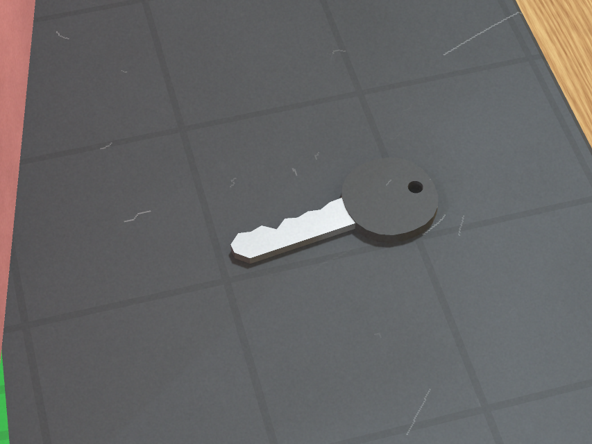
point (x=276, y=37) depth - 0.38 m
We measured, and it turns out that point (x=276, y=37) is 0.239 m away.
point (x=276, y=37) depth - 0.239 m
